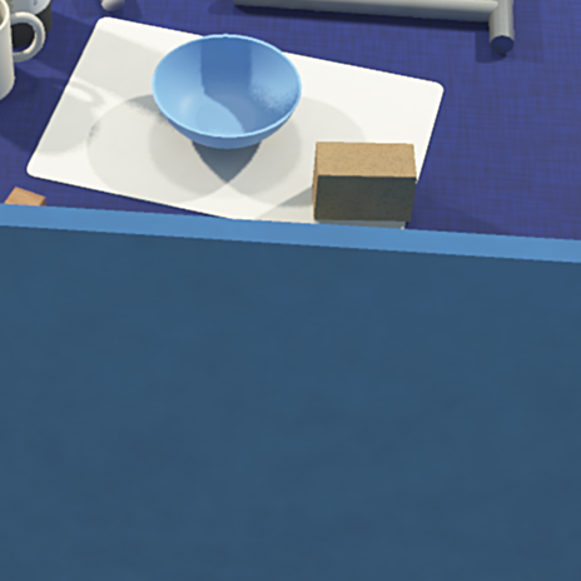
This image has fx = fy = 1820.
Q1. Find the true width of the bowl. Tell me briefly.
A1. Just about 0.5 ft.

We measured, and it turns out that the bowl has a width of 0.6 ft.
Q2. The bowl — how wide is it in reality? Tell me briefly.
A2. From what you told me, 0.6 ft.

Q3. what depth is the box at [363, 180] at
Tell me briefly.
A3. That's 7 ft.

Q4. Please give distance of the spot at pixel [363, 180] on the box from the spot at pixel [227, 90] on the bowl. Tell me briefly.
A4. 0.9 ft

